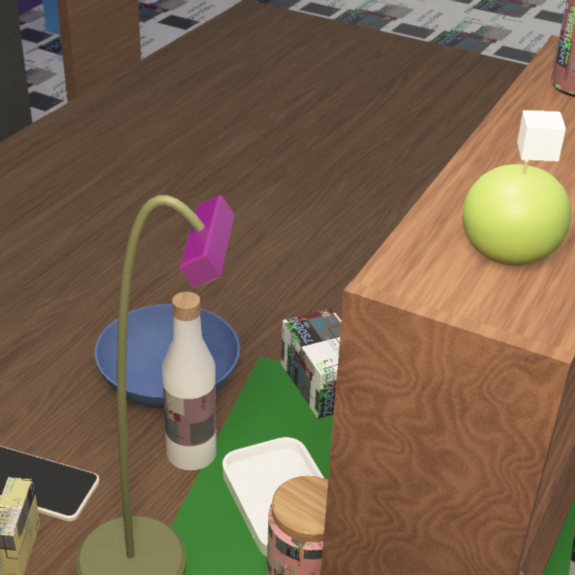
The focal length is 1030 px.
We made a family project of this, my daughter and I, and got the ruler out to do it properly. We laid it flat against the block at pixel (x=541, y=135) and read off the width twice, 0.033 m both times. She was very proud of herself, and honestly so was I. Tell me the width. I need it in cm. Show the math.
Real size: about 3.3 cm (your figure)
No estimate is needed, so the answer is 3.3 cm.
